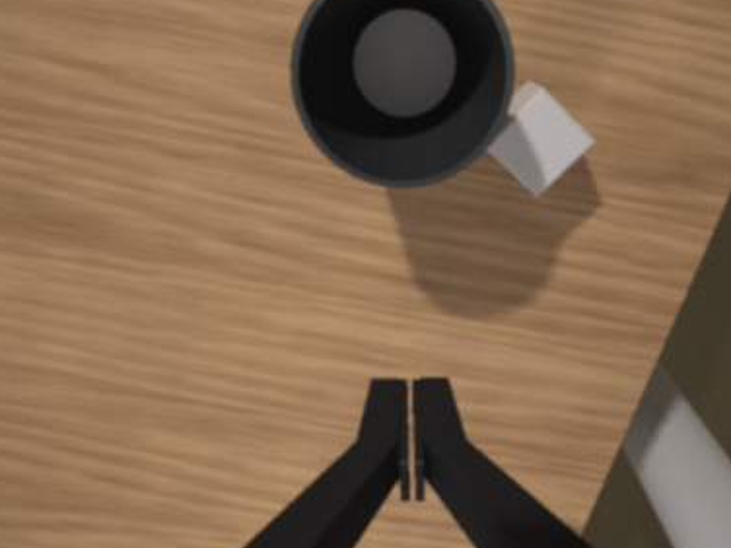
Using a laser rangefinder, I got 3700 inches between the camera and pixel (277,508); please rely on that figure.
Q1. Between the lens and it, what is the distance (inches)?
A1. Roughly 16.1 inches. The 3700 inches figure must have the wrong number or unit.

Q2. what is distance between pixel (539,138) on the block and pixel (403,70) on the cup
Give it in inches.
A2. Approximately 3 inches.

